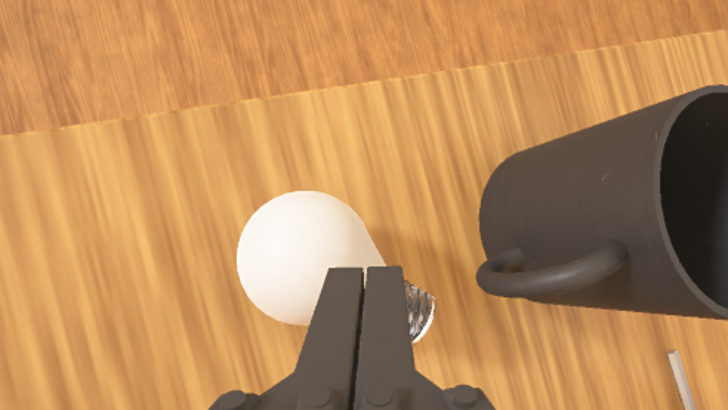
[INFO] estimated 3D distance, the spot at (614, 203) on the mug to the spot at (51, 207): 21.7 cm
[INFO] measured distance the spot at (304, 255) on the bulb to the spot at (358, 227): 2.7 cm
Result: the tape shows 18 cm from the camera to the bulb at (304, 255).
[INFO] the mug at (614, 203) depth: 17.9 cm
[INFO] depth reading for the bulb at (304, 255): 18 cm
